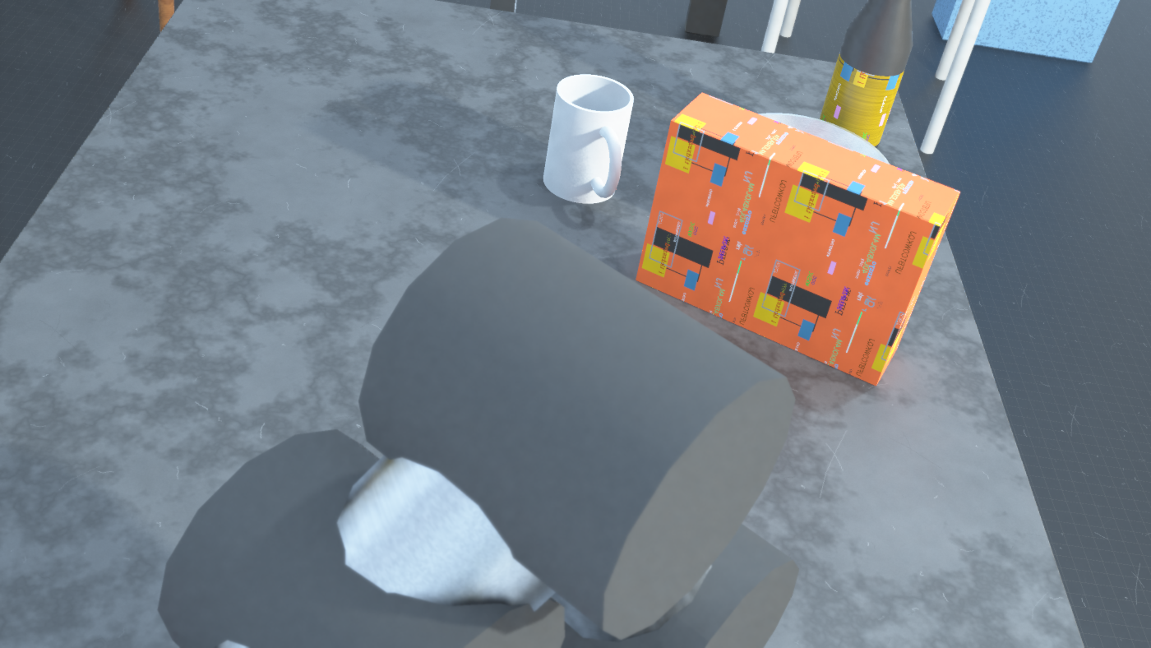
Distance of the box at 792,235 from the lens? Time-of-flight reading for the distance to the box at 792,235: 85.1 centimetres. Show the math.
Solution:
Depth ≈ 85.1 cm (given)
No estimate is needed, so the answer is 85.1 cm.
